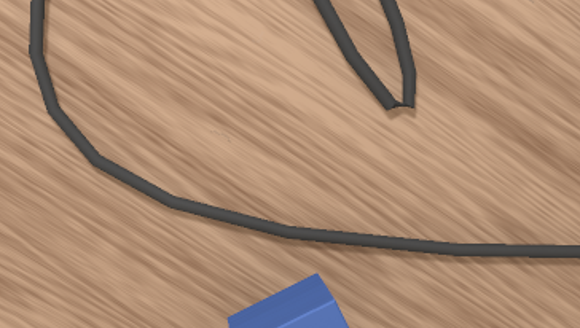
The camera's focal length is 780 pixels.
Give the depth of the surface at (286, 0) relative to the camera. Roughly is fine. ~24 cm.
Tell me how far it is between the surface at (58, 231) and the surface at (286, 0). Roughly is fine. ~10 cm.
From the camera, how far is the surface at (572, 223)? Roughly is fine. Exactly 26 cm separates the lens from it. 26 cm.
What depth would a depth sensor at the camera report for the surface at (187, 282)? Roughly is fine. ~25 cm.
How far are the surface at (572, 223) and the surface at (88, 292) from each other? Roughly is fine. ~15 cm.
